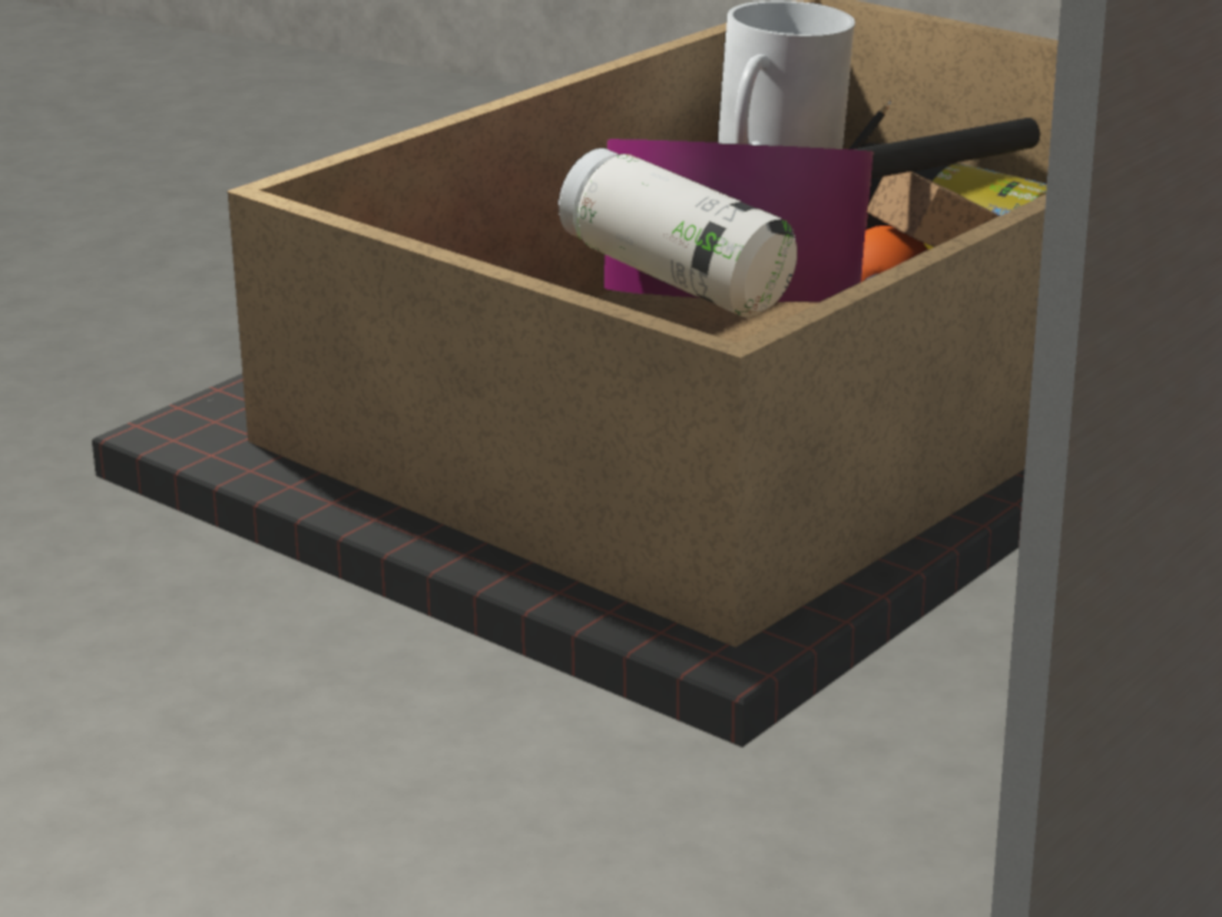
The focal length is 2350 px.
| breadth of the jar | 0.06 m. |
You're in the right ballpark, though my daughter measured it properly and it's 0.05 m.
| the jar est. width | 0.05 m. |
